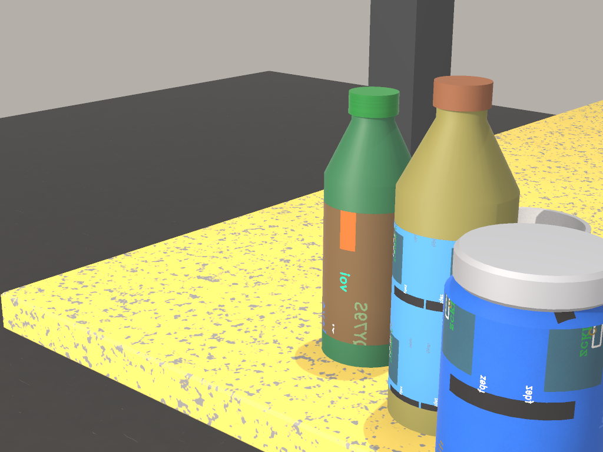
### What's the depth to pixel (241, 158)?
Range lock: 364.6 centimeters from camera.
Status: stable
It's 364.6 centimeters away.

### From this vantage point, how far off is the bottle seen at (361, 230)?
Depth: 47.2 centimeters.

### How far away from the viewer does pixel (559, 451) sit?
Depth: 32 centimeters.

